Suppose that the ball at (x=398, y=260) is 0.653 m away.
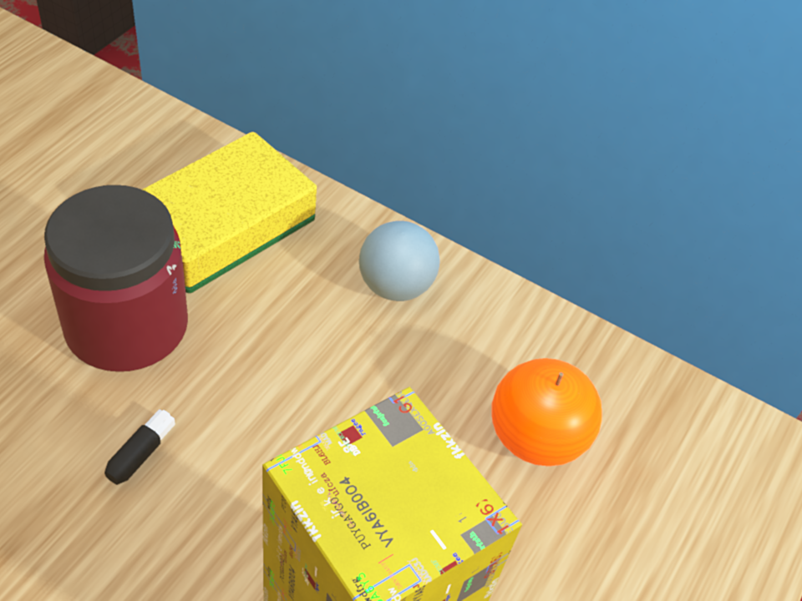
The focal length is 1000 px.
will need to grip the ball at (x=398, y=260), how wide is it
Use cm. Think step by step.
Distance = 65.3 cm (given)
Opposite edges: (363, 278), (434, 243)
Apparent size = √((434 - 363)² + (278 - 243)²) = 79 px
Actual size = distance · apparent size / focal length = 65.3 · 79 / 1000 = 5.2 cm
